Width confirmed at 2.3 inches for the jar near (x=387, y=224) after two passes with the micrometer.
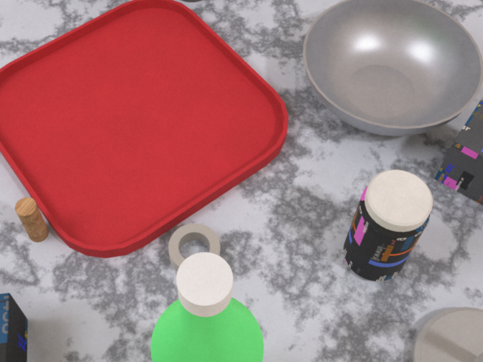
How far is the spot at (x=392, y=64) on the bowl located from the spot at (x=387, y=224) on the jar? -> Approximately 12 inches
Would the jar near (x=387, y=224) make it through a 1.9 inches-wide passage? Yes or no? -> No
